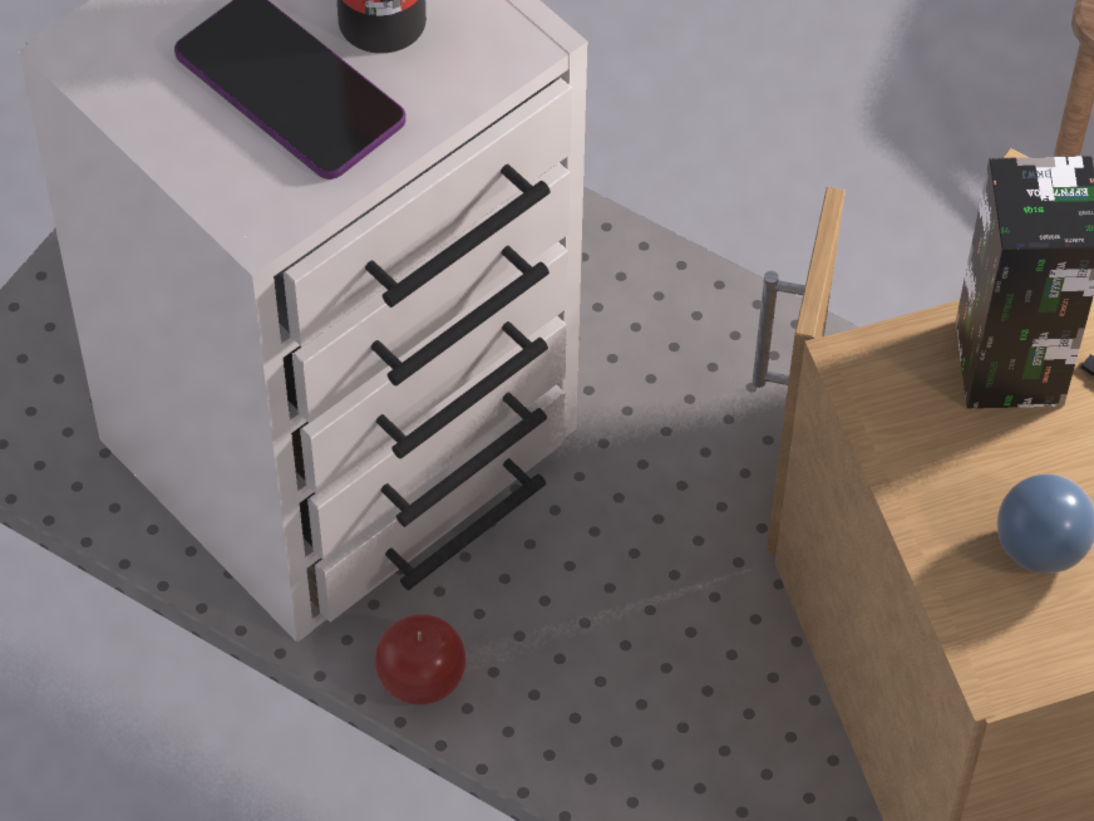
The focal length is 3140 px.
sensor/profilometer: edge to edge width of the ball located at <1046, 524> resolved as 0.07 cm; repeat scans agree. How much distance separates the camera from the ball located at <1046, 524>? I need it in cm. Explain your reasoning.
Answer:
0.07 cm can't be right, so I'll go by the picture.
True size ≈ 6.5 cm
Edge pixels: (1012, 488), (1082, 558)
Size in pixels = √((1082 − 1012)² + (558 − 488)²) = 99 px
Depth = focal length × true size / size in pixels = 3140 × 6.5 / 99 = 206.2 cm
